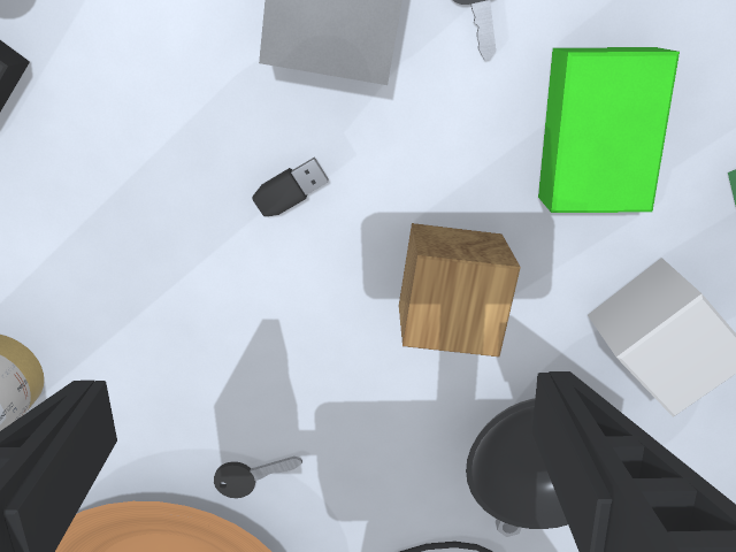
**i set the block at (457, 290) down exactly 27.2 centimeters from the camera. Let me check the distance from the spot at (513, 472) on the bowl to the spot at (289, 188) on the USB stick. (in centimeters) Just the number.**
19.6

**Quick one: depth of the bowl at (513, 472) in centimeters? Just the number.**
35.6

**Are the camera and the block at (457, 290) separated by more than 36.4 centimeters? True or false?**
False

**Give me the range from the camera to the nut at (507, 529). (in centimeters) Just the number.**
37.2

